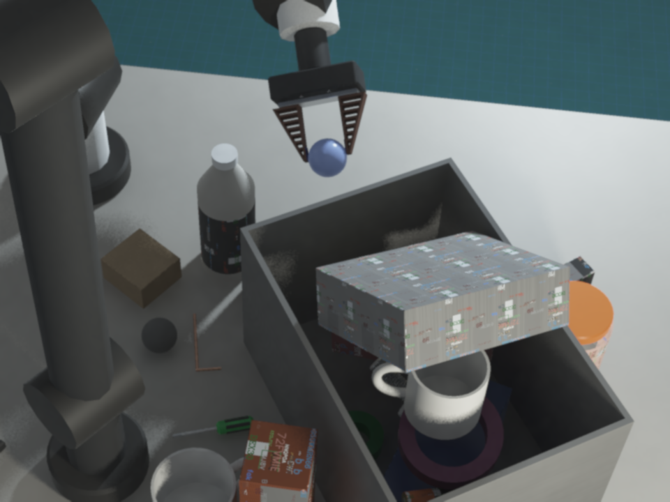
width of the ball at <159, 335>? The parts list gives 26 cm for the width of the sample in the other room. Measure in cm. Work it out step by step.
Distance ≈ 157.9 cm
Edges: (146, 348), (171, 322)
Span in the image = √((171 − 146)² + (348 − 322)²) = 36 px
Focal length ≈ 1330 px
True span = distance × span in the image / focal length = 157.9 × 36 / 1330 = 4.3 cm
